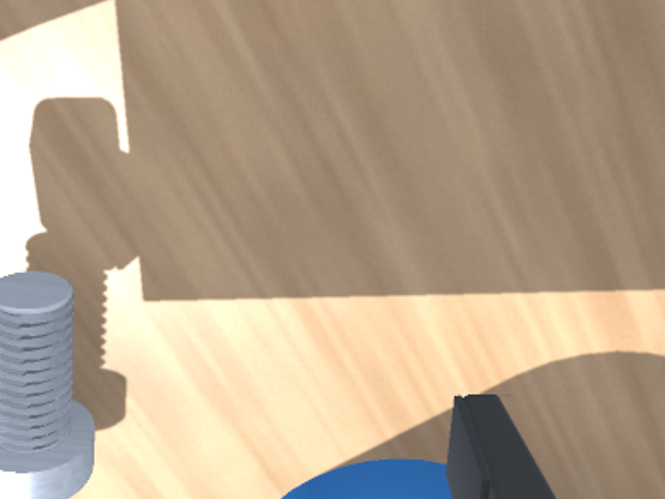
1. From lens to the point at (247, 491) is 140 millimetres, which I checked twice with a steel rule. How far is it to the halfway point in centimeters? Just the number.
7
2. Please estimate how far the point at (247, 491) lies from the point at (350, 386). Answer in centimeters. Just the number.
3
